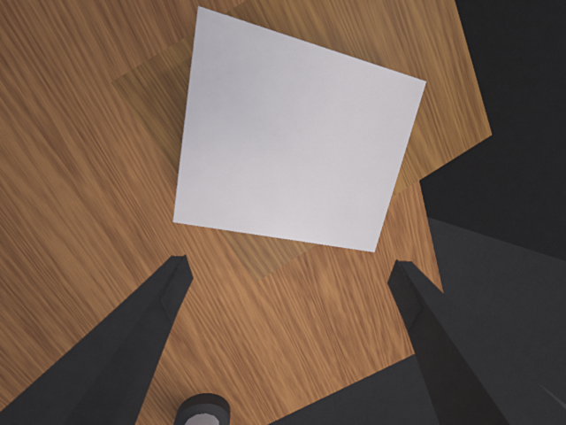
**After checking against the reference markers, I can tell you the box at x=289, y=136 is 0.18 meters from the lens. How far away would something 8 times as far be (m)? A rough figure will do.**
1.44 meters

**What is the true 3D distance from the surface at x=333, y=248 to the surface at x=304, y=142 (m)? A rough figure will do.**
0.14 meters

